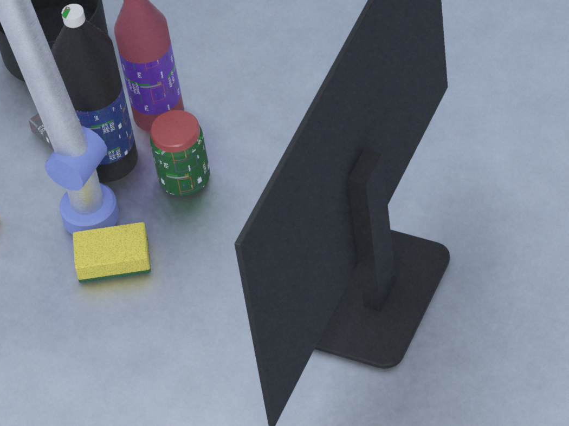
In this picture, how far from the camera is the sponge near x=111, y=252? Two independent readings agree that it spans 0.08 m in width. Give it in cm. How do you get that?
Physical size = 8.0 cm (from the question)
Opposite edges: (107, 227), (115, 277)
Size in pixels = sqrt((115 - 107)^2 + (277 - 227)^2) = 51 px
Focal length ≈ 2480 px
Depth = focal length * physical size / size in pixels = 2480 * 8.0 / 51 = 389.0 cm
